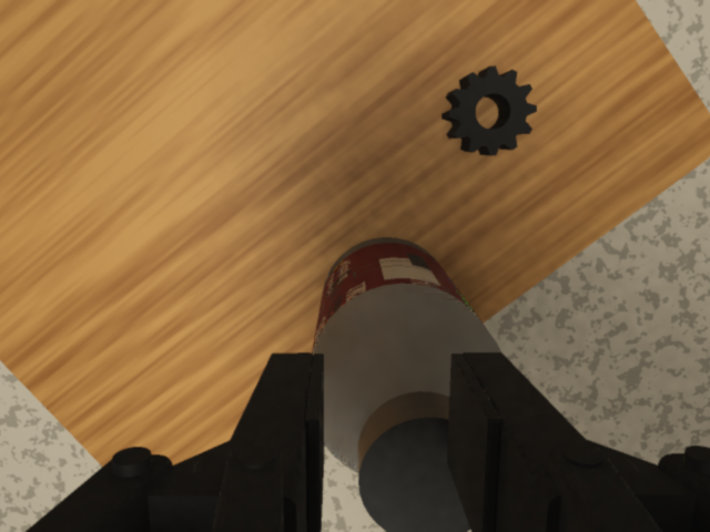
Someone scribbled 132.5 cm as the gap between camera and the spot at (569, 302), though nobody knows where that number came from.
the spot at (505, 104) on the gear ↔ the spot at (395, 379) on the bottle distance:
14.4 cm.
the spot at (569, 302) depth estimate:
27.5 cm.
